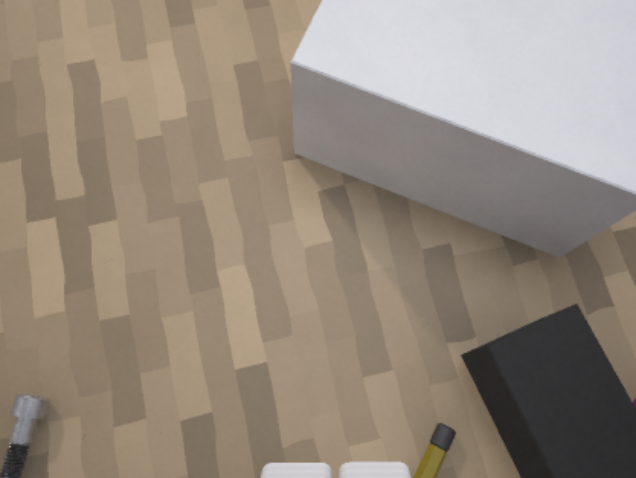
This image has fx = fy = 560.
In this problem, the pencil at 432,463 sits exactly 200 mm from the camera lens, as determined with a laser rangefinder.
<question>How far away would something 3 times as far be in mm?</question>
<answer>600 mm</answer>
